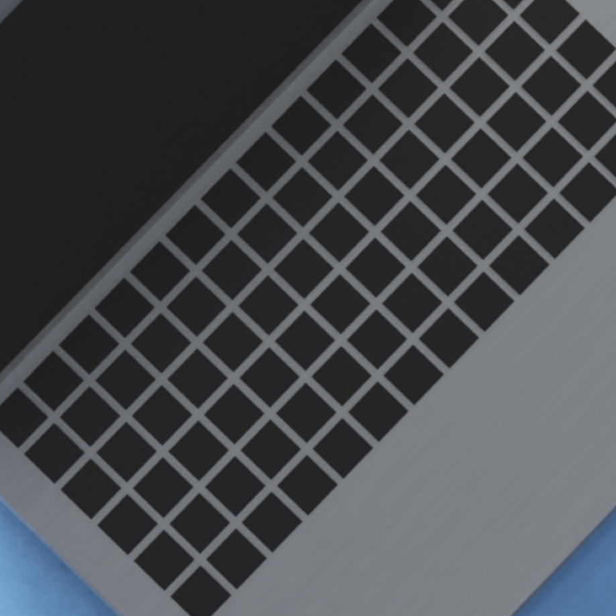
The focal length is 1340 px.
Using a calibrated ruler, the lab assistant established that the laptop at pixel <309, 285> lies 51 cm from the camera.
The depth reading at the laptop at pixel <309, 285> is 51 cm.
